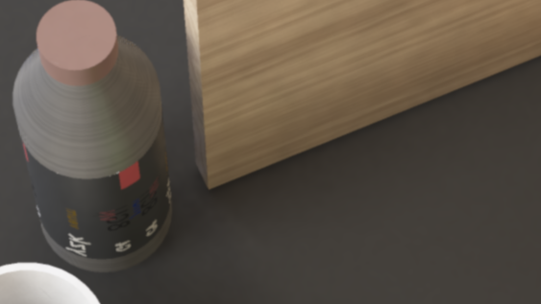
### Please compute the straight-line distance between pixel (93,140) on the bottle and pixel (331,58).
Straight line: 117 millimetres.

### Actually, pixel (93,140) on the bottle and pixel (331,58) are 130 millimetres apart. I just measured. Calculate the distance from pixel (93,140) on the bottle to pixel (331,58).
130 millimetres, going by the figure you gave.

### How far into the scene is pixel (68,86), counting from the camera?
Depth: 948 millimetres.

